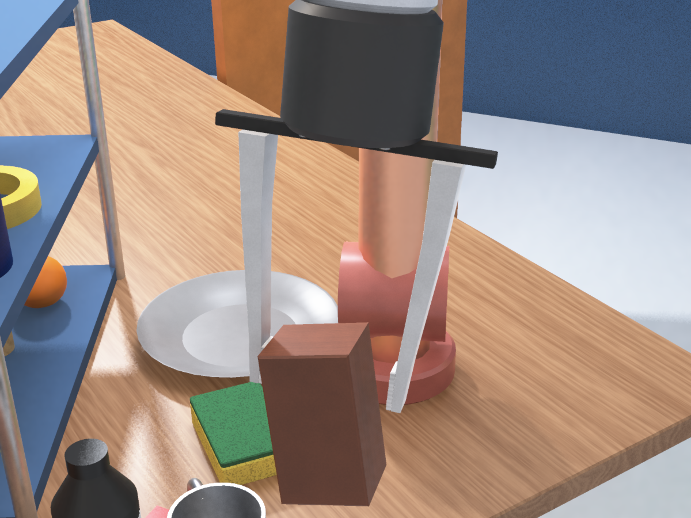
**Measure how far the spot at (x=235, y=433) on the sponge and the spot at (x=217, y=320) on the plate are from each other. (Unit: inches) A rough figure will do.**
10 inches

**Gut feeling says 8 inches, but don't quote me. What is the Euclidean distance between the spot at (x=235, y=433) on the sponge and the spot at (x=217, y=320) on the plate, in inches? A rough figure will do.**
10 inches

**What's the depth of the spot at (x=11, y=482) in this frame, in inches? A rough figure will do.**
32 inches

